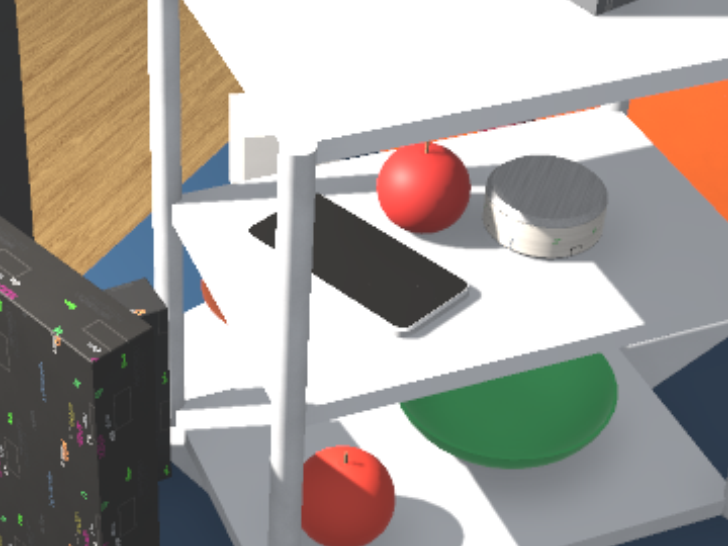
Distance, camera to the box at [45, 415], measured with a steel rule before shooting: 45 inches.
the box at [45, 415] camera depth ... 45 inches
